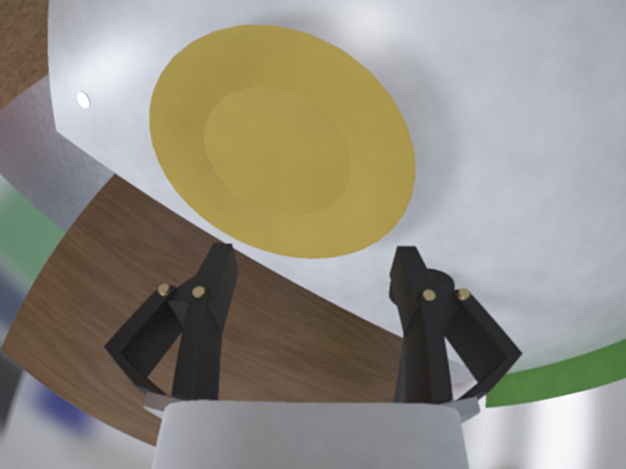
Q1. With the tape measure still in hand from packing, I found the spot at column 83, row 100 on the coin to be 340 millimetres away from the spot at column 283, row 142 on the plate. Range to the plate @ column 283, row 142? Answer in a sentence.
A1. The camera is separated from the plate @ column 283, row 142 by 282 millimetres.

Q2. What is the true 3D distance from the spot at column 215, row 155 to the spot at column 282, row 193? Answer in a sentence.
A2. The distance from the spot at column 215, row 155 to the spot at column 282, row 193 is 98 millimetres.

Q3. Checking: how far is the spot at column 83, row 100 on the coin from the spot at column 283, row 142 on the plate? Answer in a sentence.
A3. A straight line from the spot at column 83, row 100 on the coin to the spot at column 283, row 142 on the plate would be 340 millimetres long.

